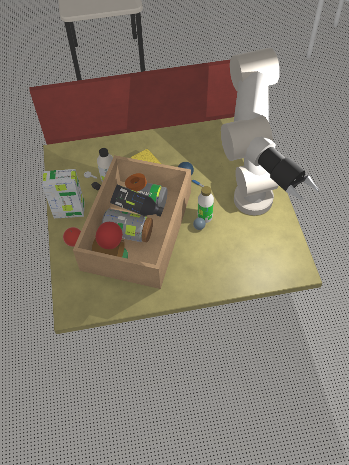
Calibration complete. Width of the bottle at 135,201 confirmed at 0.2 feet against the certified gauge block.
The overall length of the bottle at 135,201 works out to 0.5 feet.
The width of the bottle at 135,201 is 0.2 feet.
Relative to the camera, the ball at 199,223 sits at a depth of 5.4 feet.
